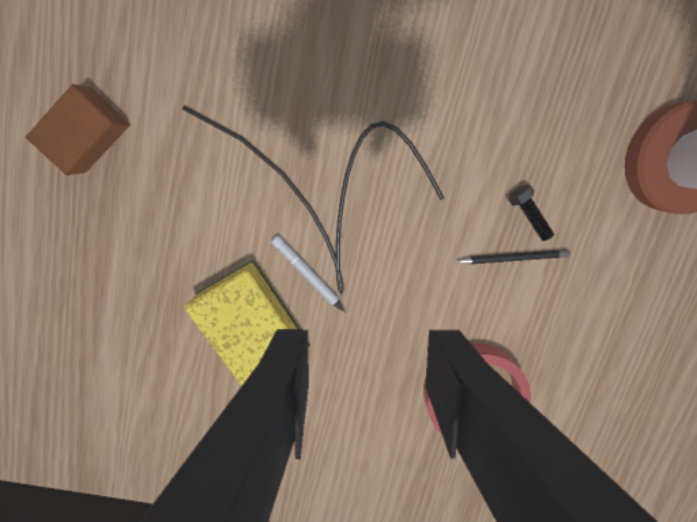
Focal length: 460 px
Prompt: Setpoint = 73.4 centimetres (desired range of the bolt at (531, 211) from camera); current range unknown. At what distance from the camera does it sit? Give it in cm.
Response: Estimated at 38 cm.

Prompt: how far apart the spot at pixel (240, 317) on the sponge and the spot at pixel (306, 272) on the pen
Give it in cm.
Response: It comes to 6.6 cm.

